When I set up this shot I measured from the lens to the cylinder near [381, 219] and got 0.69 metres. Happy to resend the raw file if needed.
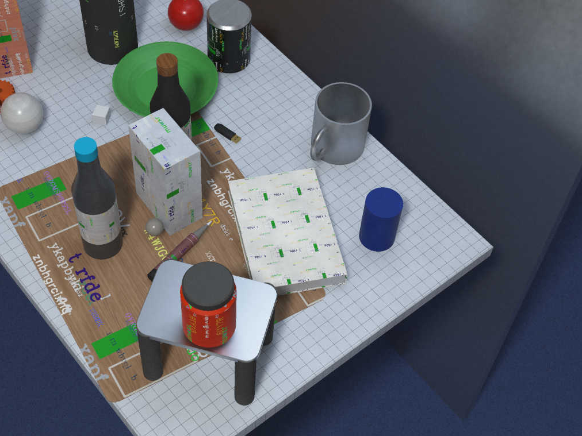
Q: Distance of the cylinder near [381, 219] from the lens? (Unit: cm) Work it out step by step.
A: Depth ≈ 69.0 cm (from the question)
There's nothing to calculate: the depth is 69.0 cm.
